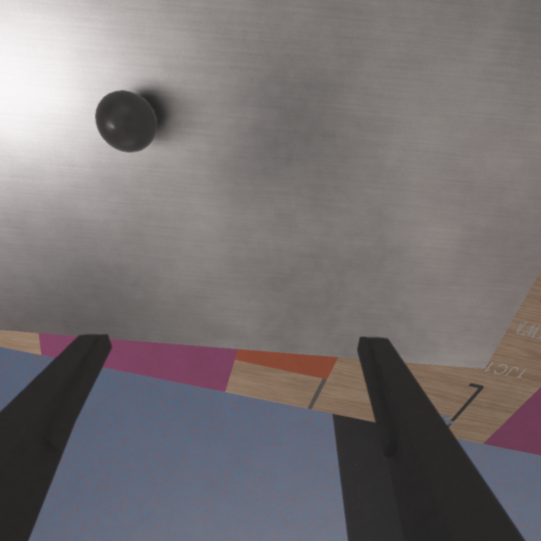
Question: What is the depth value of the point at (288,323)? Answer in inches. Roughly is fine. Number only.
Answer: 10

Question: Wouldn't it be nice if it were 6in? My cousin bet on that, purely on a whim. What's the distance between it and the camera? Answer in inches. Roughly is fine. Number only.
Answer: 10

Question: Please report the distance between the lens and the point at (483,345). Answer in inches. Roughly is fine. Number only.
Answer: 11

